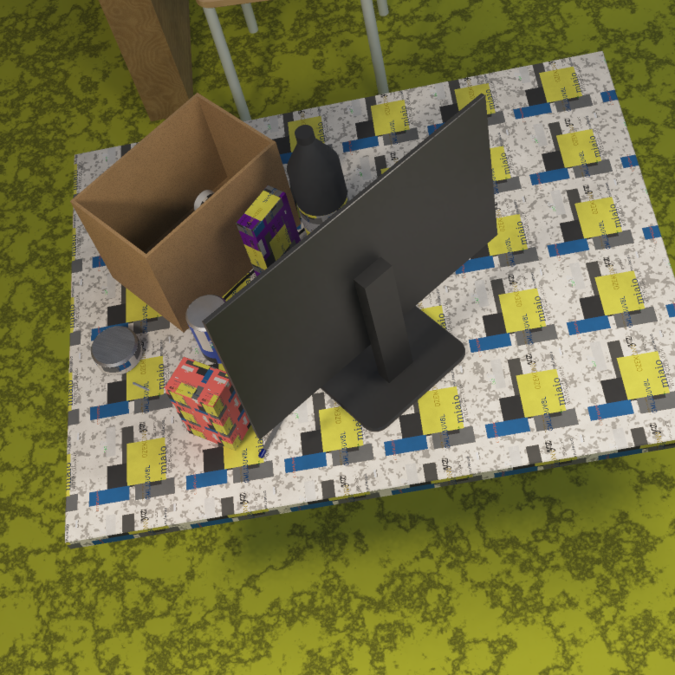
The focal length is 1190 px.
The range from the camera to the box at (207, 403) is 6 feet.
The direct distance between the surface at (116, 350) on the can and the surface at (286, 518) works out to 2.3 feet.
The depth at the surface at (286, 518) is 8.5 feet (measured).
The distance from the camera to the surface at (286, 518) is 8.5 feet.
